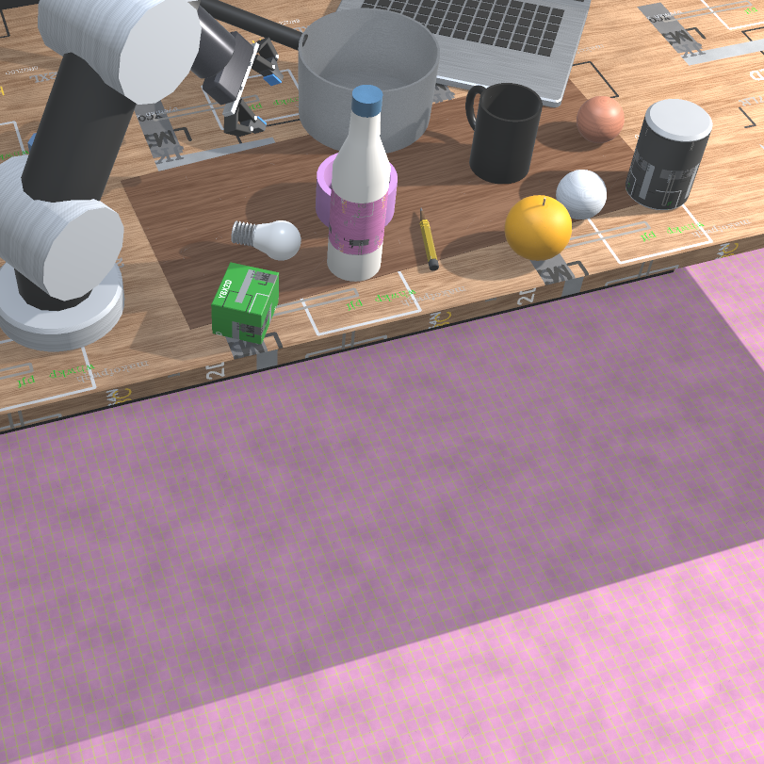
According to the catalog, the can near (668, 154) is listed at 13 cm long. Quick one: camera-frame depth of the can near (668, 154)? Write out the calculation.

True size = 13.0 cm (given)
Edges: (649, 207), (685, 100)
Apparent size = √((685 - 649)² + (207 - 100)²) = 113 px
Focal length ≈ 1260 px
Depth = focal length · true size / apparent size = 1260 · 13.0 / 113 = 145.0 cm
